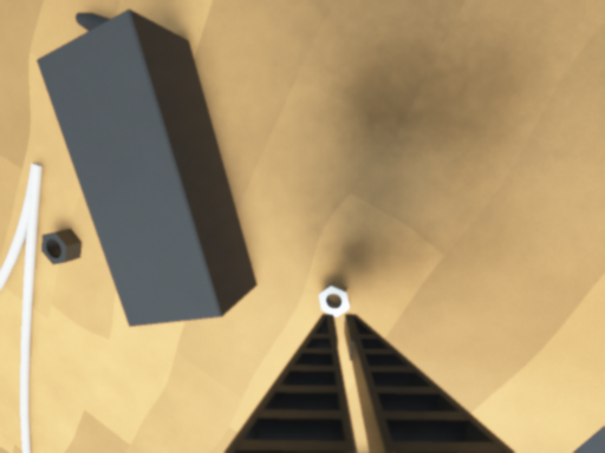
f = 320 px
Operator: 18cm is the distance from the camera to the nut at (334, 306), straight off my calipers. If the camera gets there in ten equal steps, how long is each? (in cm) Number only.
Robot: 1.8
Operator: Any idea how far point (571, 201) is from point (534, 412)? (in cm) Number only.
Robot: 10.9
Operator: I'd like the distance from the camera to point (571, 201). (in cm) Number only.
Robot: 14
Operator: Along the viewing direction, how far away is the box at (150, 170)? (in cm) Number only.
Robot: 15
